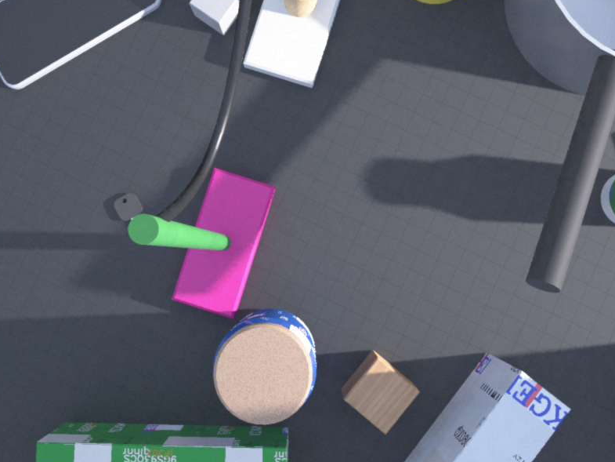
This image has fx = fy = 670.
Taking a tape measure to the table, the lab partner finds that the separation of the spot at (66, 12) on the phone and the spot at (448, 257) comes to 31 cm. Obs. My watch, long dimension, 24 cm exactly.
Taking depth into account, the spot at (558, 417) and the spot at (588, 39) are 21.3 cm apart.
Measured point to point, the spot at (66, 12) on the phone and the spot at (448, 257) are 31 cm apart.
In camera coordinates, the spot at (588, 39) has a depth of 37.7 cm.
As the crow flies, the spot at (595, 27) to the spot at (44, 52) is 37.8 cm.
